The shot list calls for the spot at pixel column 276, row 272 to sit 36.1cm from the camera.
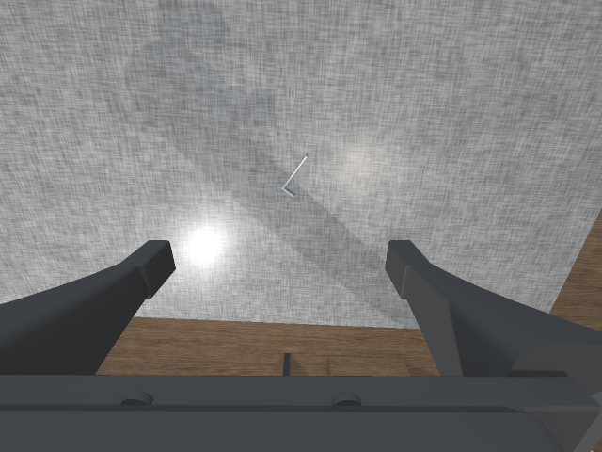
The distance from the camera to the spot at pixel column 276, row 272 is 44.9cm.
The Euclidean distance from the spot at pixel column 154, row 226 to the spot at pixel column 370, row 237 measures 35cm.
